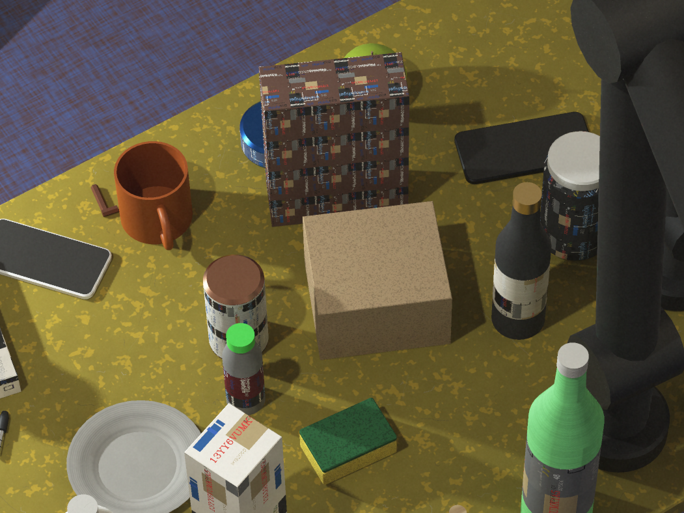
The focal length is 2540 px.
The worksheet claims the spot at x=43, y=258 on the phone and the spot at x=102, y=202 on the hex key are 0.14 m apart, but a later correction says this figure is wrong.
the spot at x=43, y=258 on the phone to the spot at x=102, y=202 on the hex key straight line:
0.1 m
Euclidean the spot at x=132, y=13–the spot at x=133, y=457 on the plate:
1.38 m
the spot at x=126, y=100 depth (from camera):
3.87 m
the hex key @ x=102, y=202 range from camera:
2.93 m
